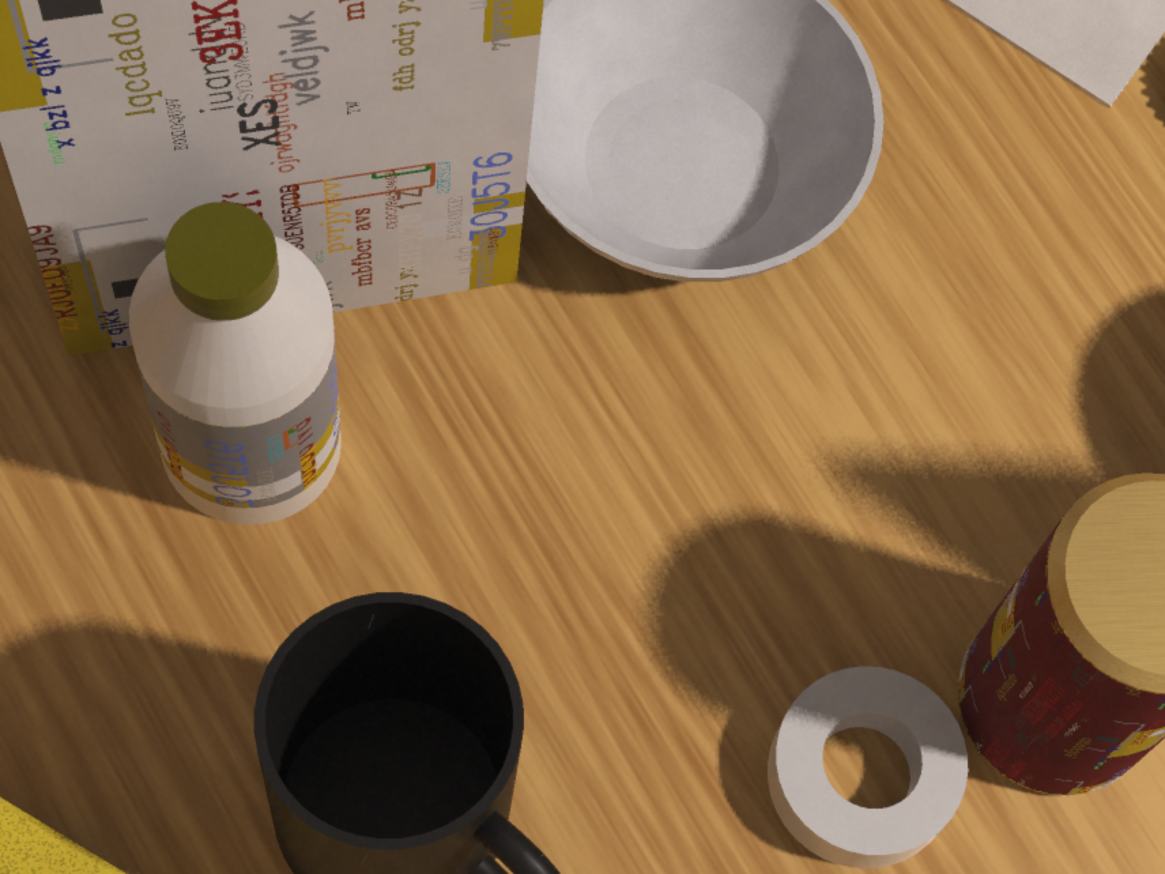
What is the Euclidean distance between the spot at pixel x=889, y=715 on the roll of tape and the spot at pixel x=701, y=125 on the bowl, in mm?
I get 226 mm.
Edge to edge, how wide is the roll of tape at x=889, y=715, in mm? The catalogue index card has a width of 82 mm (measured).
roughly 61 mm
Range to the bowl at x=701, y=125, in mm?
Close to 820 mm.
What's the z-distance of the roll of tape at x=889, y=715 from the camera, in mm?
739 mm.
